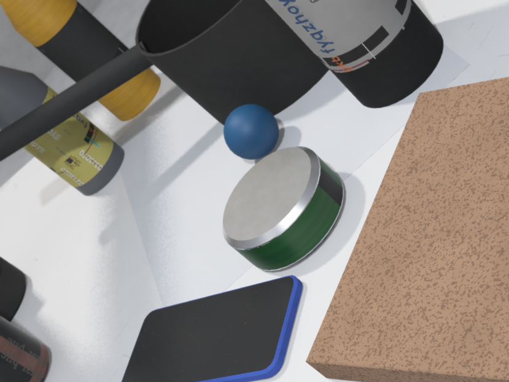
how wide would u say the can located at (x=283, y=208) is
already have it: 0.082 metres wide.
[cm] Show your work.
True size = 8.2 cm (as stated)
No estimate is needed, so the answer is 8.2 cm.
